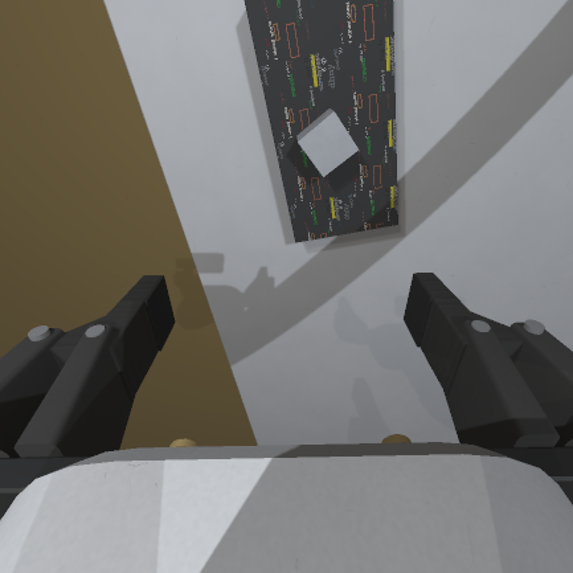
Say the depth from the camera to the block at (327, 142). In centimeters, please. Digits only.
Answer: 28.8
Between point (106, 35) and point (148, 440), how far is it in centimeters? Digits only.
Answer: 218.6
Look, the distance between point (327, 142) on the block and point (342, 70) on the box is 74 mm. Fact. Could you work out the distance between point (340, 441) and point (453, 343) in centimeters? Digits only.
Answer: 73.1
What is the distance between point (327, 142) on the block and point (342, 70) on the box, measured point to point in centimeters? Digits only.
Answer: 7.4
